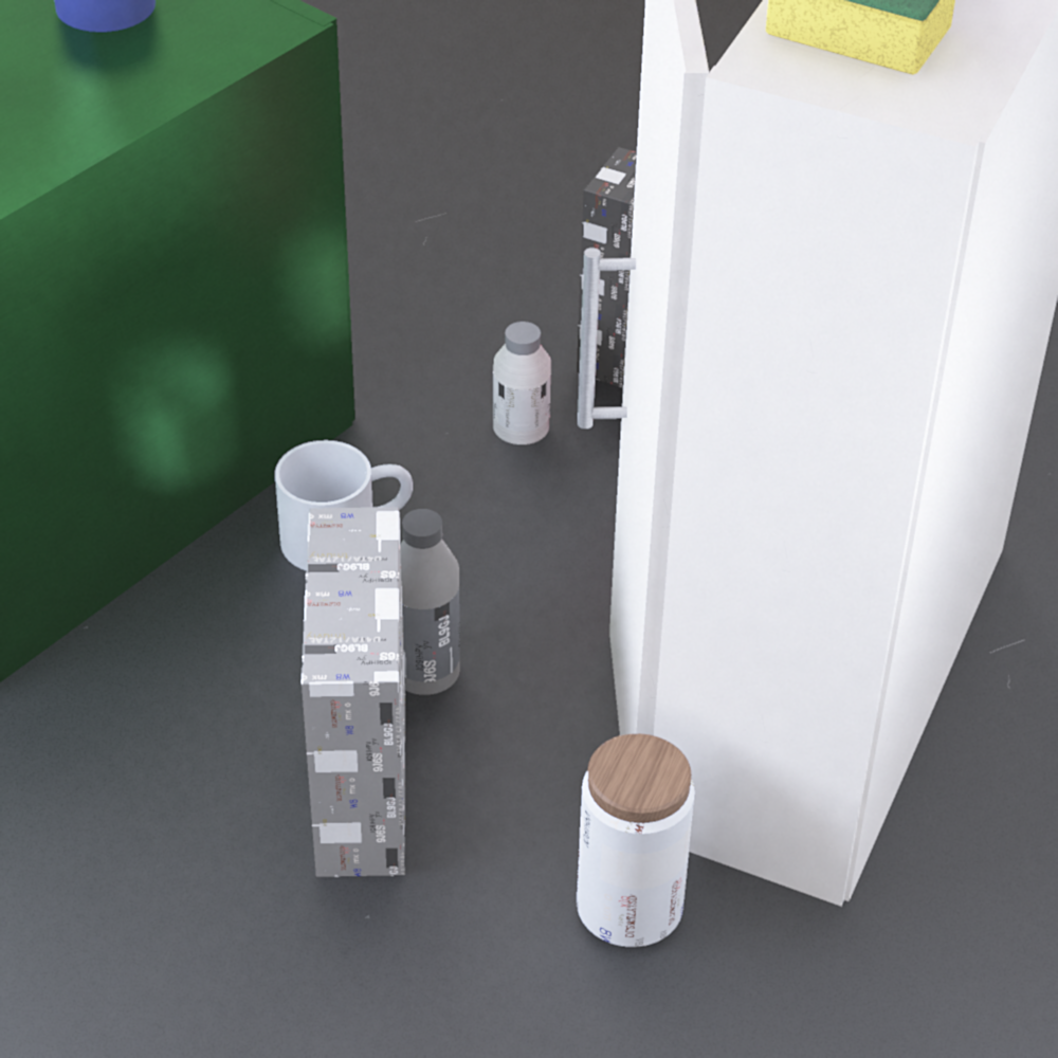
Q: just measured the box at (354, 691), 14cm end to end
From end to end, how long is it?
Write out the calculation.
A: Actual size = 14.0 cm (as stated)
Answer: 14.0 cm
